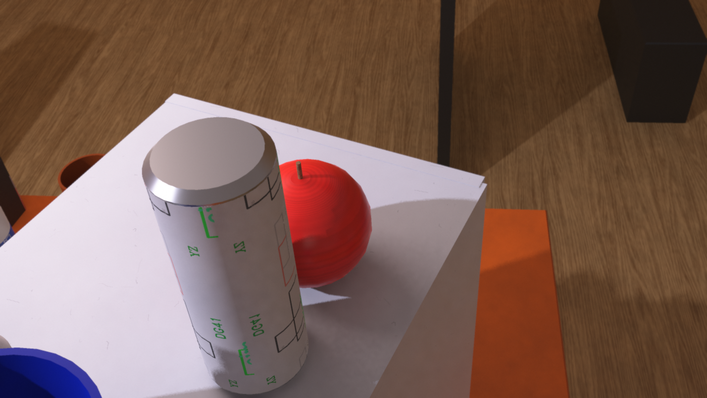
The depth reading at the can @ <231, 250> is 289 millimeters.
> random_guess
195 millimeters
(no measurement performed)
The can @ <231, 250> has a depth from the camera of 289 millimeters.
